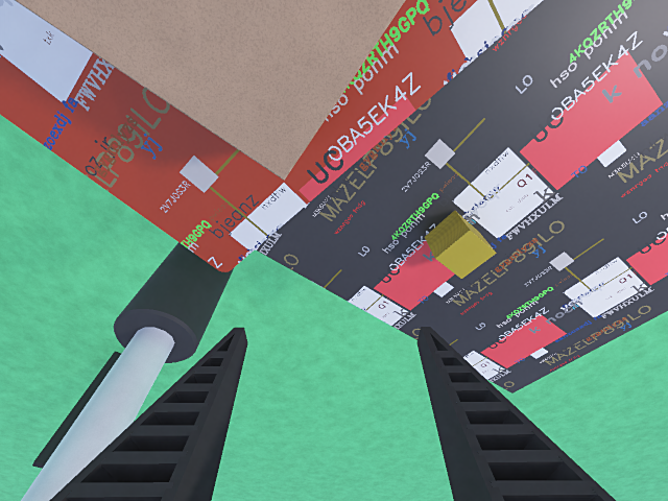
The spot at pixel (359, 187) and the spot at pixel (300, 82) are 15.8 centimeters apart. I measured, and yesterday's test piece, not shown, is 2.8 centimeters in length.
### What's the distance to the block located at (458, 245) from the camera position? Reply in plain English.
Depth: 30.3 centimeters.

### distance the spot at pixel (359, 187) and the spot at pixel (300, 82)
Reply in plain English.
The answer is 15.8 centimeters.

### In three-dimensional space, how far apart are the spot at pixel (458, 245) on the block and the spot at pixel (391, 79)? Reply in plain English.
I get 16.9 centimeters.

